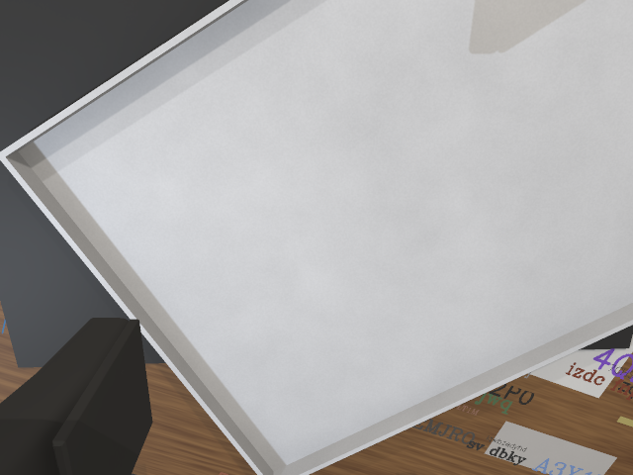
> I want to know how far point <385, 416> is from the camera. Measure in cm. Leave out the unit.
23
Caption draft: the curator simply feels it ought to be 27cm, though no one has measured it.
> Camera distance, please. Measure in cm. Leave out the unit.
23
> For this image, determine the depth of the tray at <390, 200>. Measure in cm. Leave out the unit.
19.3
